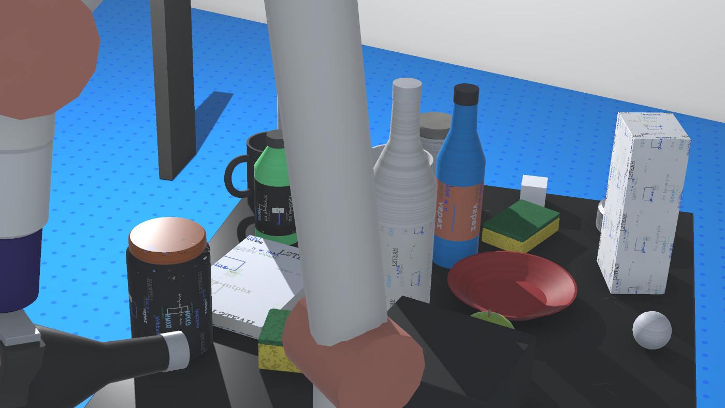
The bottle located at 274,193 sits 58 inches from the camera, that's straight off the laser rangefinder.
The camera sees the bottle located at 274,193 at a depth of 58 inches.
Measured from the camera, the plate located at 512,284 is 56.4 inches away.
